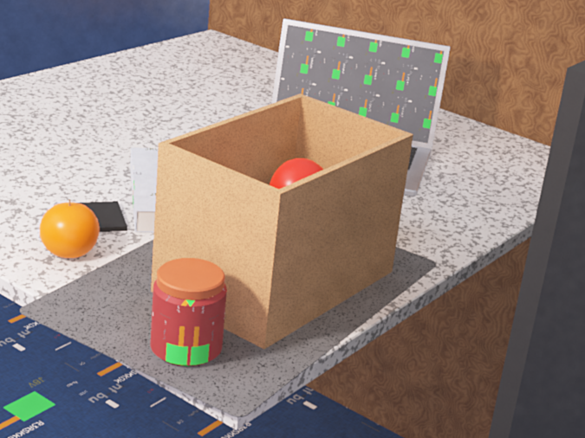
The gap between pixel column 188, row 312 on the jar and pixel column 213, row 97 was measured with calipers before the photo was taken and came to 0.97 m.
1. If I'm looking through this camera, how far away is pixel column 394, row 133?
Around 1.56 m
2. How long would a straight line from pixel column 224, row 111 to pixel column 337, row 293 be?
Around 0.74 m
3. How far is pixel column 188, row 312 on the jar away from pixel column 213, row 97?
0.97 m
